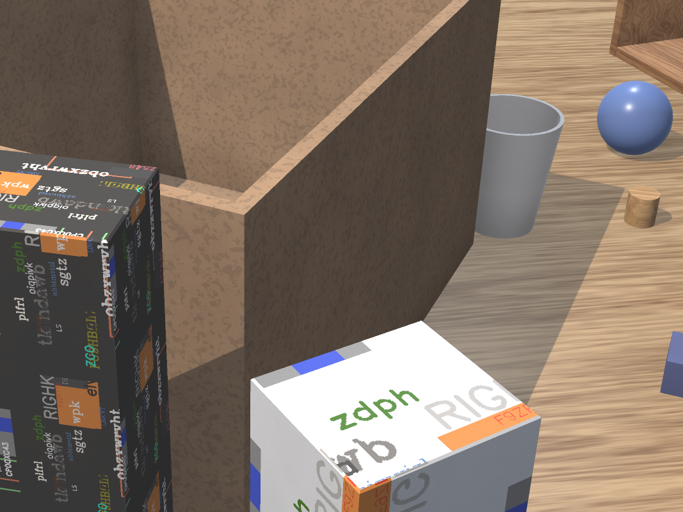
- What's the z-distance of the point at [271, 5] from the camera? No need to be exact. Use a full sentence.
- The depth of the point at [271, 5] is 88cm.
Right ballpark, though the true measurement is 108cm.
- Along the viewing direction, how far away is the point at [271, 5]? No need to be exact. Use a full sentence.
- The point at [271, 5] is at a depth of 108cm.
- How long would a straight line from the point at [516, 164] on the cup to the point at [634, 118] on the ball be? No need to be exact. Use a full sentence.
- Going straight from the point at [516, 164] on the cup to the point at [634, 118] on the ball covers 24cm.
